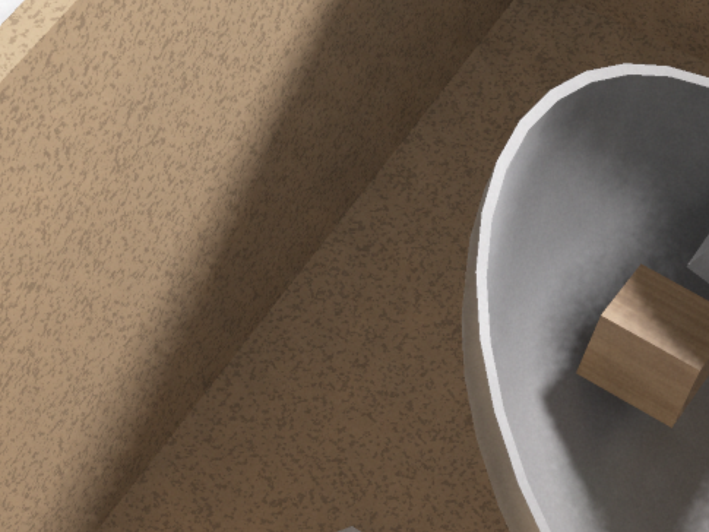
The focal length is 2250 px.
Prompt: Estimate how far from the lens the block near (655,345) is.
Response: 54.6 cm

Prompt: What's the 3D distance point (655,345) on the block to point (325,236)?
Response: 21.2 cm

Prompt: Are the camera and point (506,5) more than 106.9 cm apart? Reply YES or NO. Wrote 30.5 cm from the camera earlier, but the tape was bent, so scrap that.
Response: NO

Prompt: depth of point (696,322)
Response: 55.5 cm

